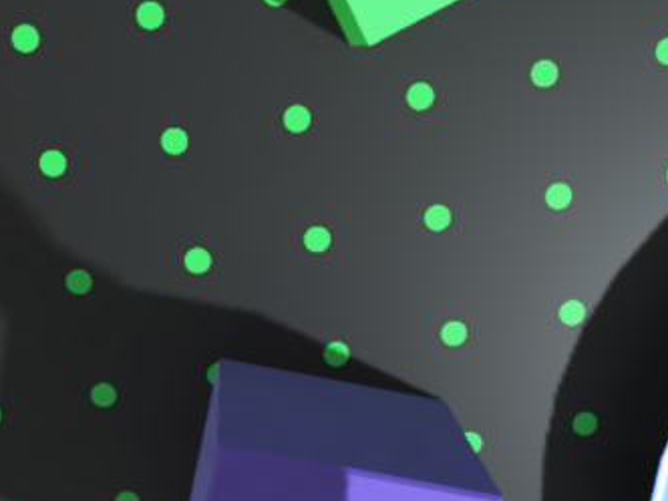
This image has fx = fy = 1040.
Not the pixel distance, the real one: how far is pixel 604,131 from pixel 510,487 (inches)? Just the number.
3.6
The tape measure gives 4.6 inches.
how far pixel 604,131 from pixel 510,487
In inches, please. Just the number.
4.6
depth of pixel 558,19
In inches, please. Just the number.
12.4
